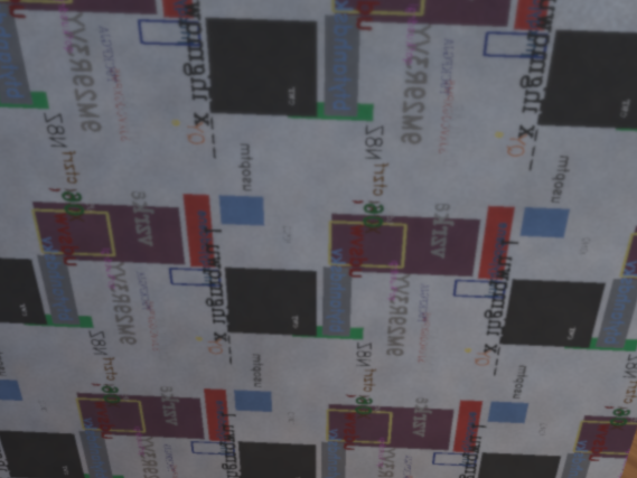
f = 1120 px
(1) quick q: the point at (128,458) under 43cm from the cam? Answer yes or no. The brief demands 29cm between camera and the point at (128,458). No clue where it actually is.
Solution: yes
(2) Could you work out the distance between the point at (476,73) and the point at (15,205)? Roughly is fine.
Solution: 10cm
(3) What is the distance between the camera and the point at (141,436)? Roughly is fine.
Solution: 29cm
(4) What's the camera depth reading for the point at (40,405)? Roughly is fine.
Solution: 29cm
